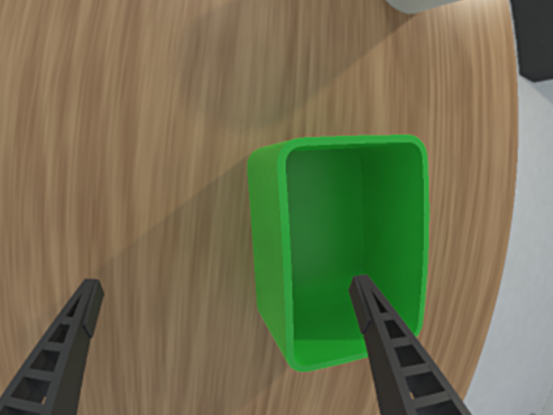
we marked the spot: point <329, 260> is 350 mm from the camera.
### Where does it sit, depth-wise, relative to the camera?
The answer is 350 mm.

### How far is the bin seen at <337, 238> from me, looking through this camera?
350 mm from the camera.

